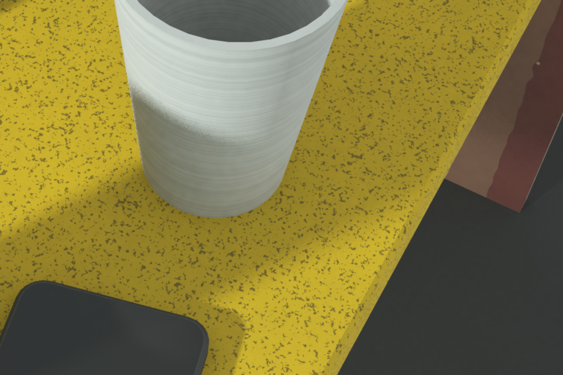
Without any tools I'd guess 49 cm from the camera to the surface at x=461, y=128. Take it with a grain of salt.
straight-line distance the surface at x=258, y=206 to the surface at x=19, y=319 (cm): 9.9
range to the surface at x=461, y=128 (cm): 55.4
